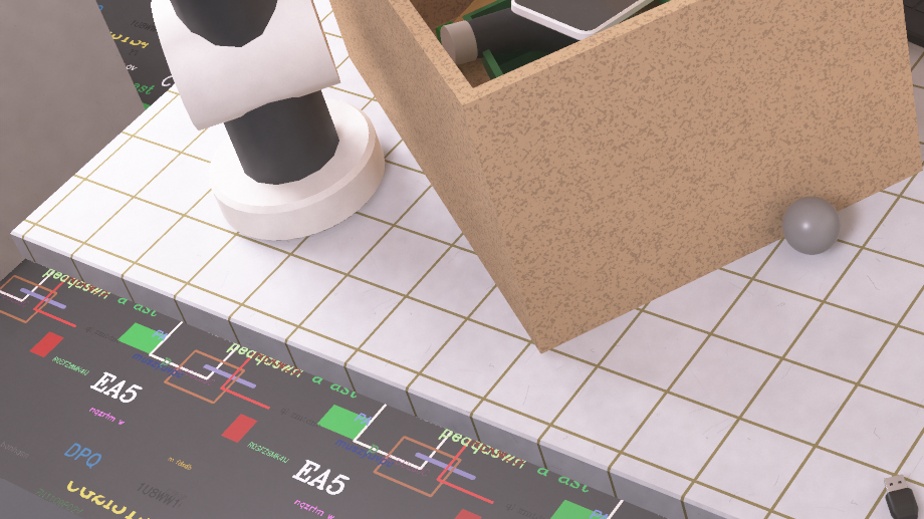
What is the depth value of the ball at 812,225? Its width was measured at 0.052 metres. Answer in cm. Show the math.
Actual size: about 5.2 cm (from the question)
Endpoints: (782, 225), (840, 225)
Size in the image = 840 - 782 = 58 px
Focal length: about 1970 px
Depth = focal length * actual size / size in the image = 1970 * 5.2 / 58 = 176.6 cm
